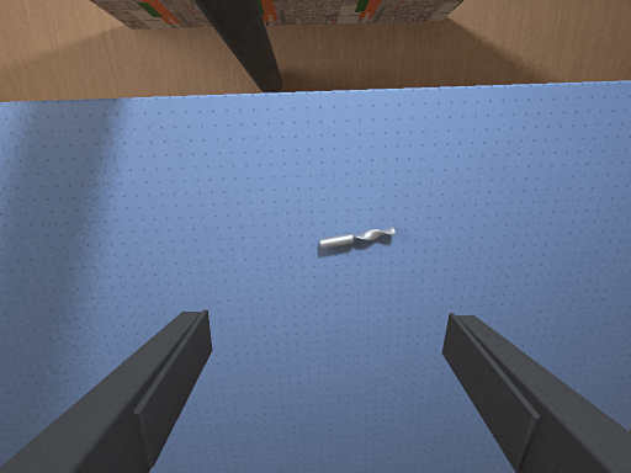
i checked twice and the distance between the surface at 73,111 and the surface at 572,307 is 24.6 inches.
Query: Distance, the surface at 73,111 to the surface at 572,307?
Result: 24.6 inches
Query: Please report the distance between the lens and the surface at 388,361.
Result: 15.1 inches
